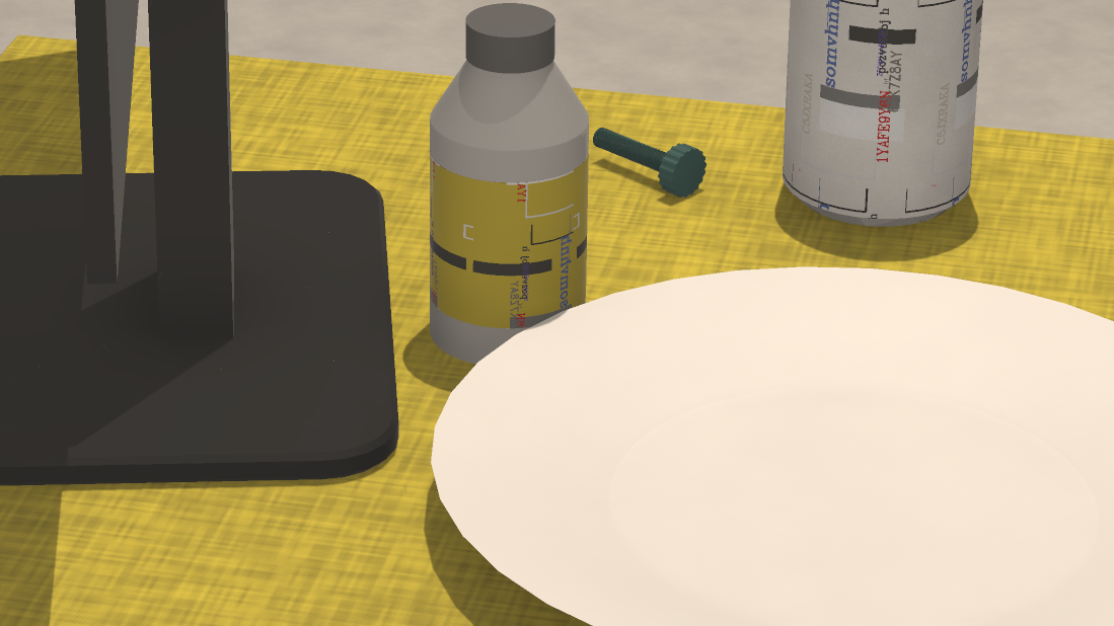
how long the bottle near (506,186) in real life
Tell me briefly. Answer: Along its longest axis, the bottle near (506,186) measures 0.11 m.
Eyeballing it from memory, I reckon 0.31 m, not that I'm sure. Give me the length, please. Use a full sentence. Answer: The longest visible dimension of the bottle near (506,186) is 0.11 m.
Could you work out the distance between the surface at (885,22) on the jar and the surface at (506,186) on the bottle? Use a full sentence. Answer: From the surface at (885,22) on the jar to the surface at (506,186) on the bottle it is 0.17 m.
